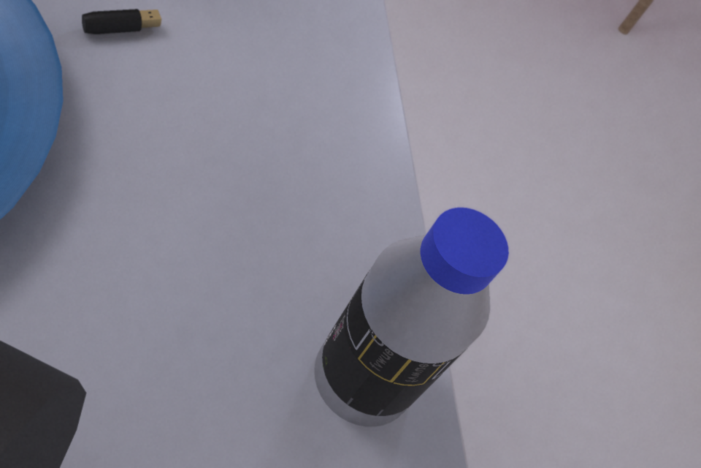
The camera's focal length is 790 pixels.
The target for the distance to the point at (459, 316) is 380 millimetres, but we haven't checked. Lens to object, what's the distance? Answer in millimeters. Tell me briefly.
It's 299 millimetres away.
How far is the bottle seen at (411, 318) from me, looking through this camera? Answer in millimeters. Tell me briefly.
Maybe 300 millimetres.
